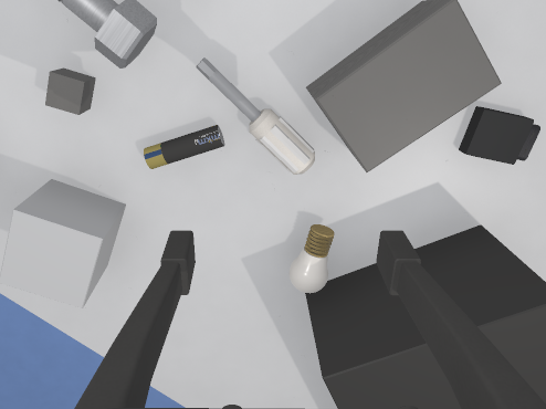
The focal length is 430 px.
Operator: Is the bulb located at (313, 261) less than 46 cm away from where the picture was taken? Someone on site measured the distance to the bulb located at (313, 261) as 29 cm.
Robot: yes
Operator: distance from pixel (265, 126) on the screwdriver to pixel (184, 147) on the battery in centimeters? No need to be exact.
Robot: 5 cm
